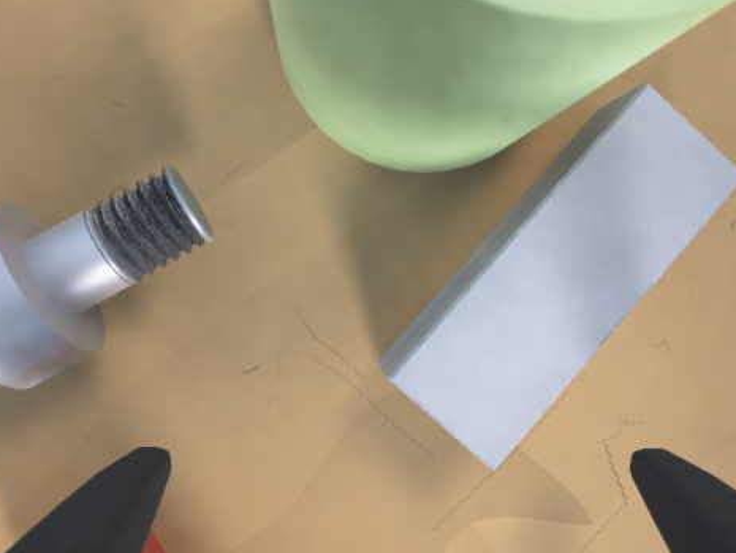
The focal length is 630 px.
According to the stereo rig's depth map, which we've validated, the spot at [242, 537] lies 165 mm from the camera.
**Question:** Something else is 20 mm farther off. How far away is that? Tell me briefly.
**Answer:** That would be 185 mm.

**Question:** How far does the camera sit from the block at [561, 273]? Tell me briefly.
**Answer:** The camera is 143 mm from the block at [561, 273].

